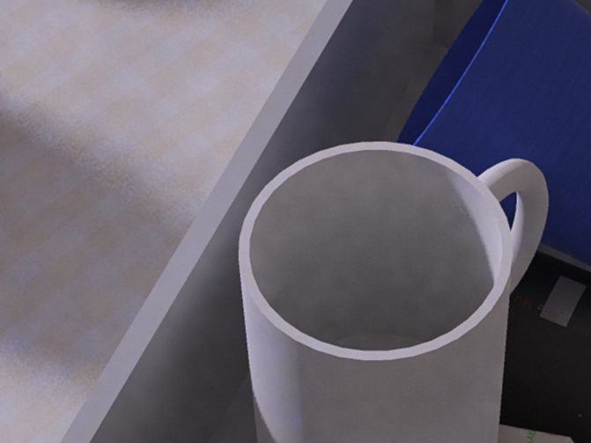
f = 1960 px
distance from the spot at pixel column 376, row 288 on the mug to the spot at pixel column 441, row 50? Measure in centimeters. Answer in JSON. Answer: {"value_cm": 18.1}
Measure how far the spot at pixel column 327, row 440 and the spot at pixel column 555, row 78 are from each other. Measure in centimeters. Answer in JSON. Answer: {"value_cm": 14.1}
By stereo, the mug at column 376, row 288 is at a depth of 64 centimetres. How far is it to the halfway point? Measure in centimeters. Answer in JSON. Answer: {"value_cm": 32}
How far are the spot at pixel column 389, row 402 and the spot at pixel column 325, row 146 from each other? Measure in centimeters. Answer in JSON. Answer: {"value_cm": 16.7}
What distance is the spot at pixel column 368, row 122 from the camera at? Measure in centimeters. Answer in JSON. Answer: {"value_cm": 74.7}
